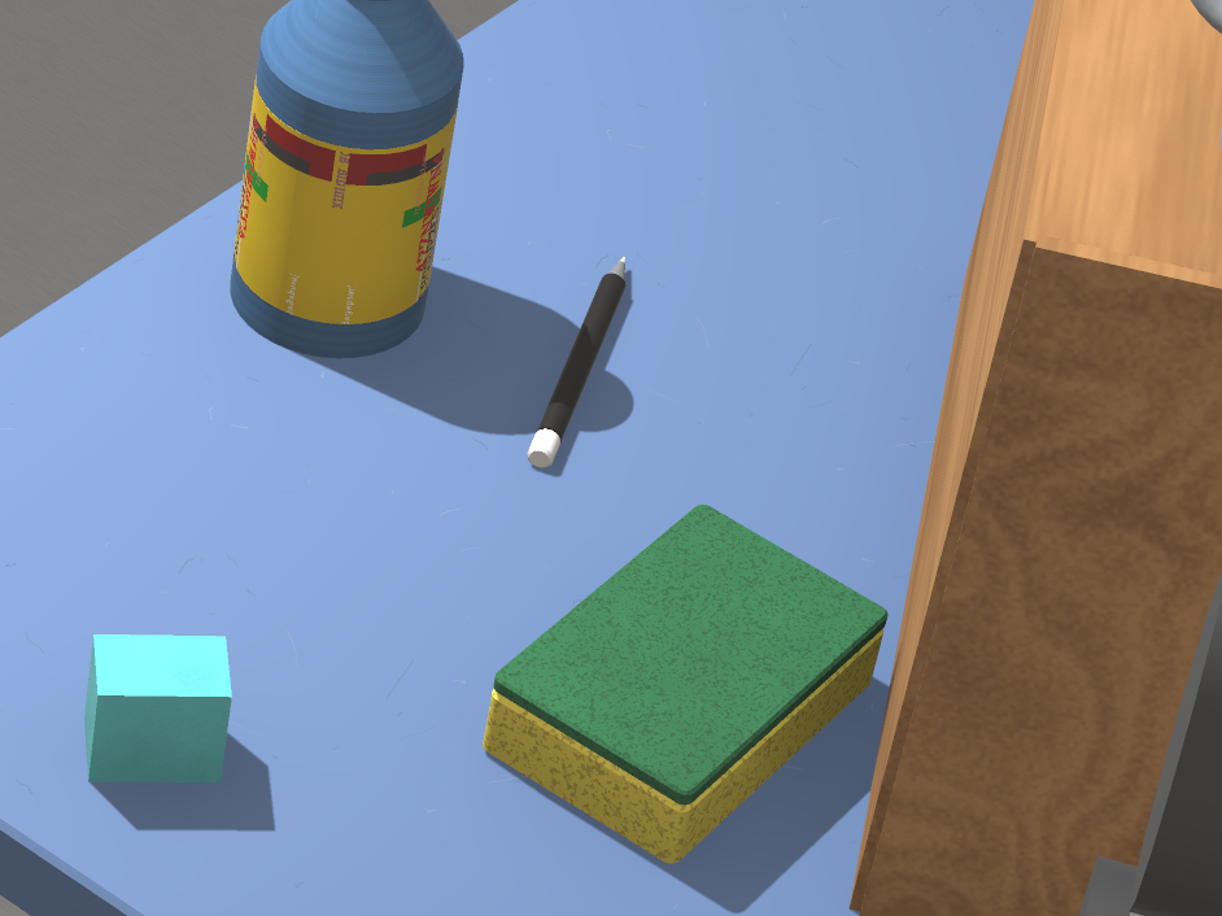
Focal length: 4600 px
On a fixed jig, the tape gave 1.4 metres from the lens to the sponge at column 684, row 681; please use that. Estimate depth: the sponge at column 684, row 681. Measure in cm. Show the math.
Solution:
Depth = 140.0 cm (given)
No estimate is needed, so the answer is 140.0 cm.
